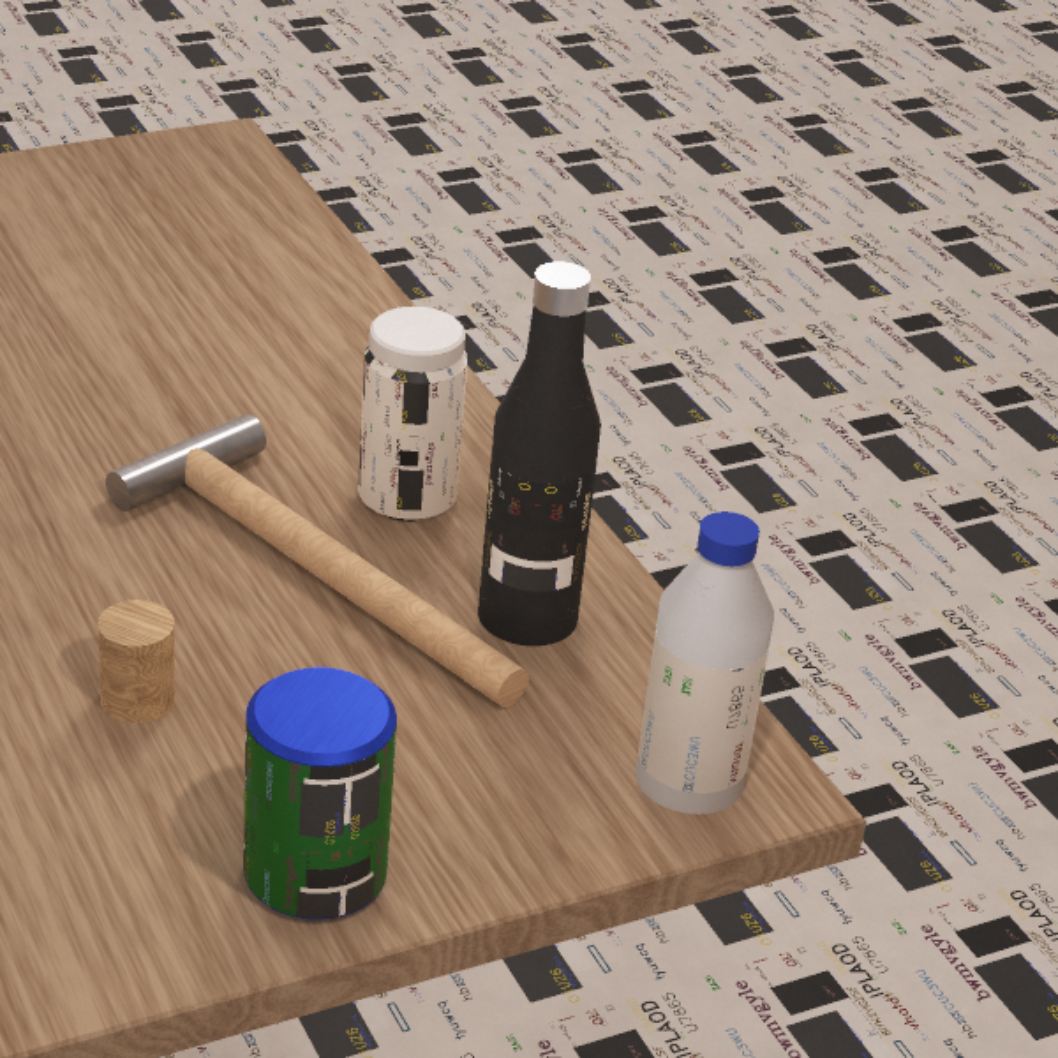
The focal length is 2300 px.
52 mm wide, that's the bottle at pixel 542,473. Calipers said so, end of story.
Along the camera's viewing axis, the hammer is 1217 mm out.
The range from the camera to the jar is 1228 mm.
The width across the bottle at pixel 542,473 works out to 52 mm.
